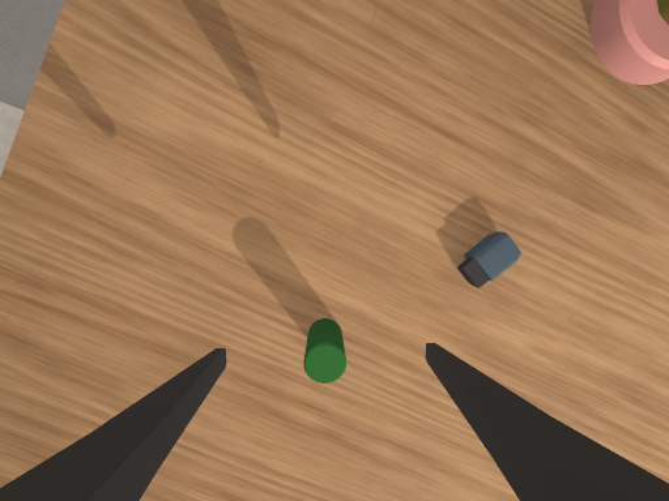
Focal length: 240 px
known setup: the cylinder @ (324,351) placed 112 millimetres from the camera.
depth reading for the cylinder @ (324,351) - 112 millimetres
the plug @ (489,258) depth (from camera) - 131 millimetres
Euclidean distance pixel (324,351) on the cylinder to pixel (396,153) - 113 millimetres
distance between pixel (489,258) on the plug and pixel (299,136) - 124 millimetres
